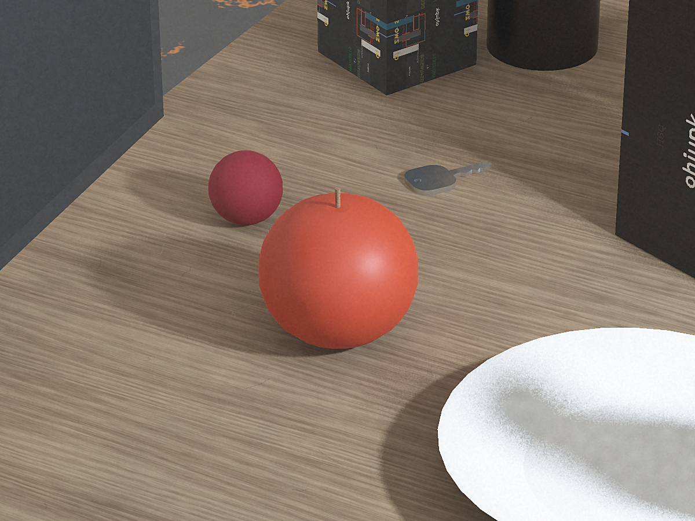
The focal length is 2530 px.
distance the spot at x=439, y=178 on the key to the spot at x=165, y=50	183.5 centimetres
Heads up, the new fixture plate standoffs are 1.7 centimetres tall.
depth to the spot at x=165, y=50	318.4 centimetres
